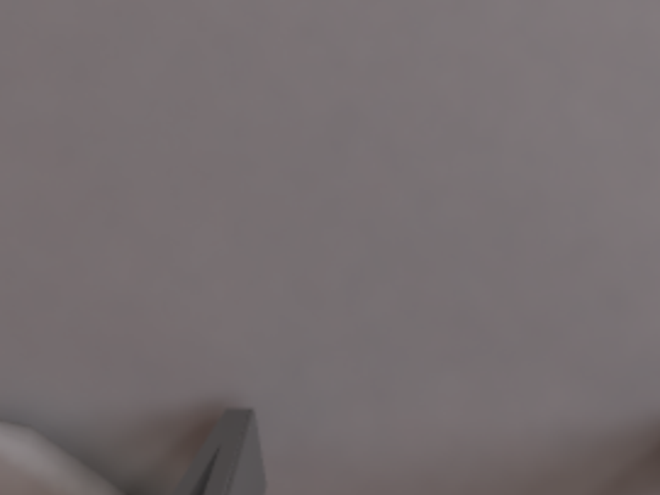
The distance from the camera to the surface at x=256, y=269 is 14 centimetres.
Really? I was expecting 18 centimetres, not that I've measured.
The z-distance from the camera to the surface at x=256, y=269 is 14 centimetres.
